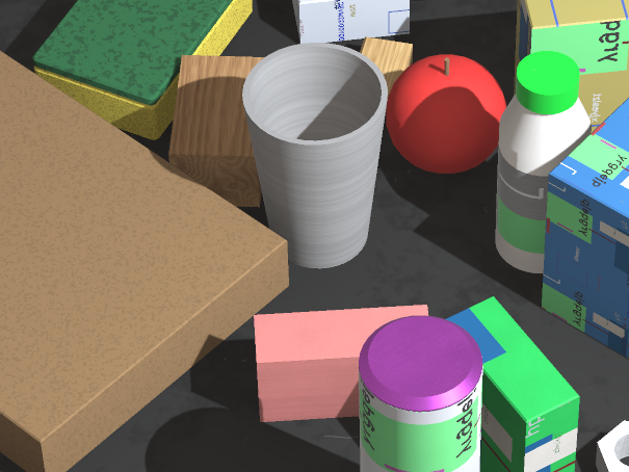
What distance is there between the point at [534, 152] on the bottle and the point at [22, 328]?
0.8 feet.

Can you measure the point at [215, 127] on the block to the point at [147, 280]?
0.3 feet.

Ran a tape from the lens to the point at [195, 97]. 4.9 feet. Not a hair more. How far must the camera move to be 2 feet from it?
2.9 feet.

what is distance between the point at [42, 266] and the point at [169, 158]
0.3 feet.

